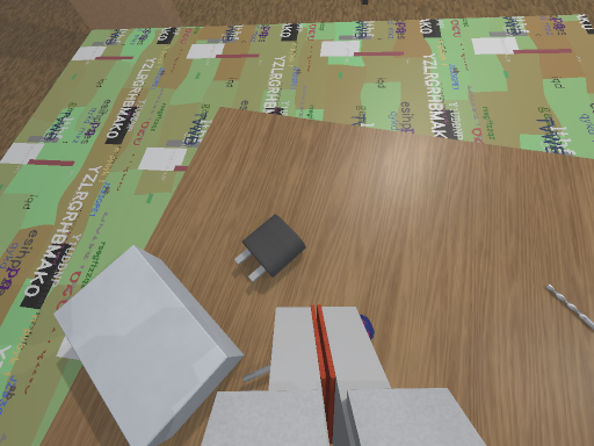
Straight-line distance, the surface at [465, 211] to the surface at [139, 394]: 31.1 cm.
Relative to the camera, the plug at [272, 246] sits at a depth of 24.1 cm.
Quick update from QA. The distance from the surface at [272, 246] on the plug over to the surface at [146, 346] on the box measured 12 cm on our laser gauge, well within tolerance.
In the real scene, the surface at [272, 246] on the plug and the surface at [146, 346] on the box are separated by 12 cm, point to point.
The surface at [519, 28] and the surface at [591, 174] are 24 cm apart.
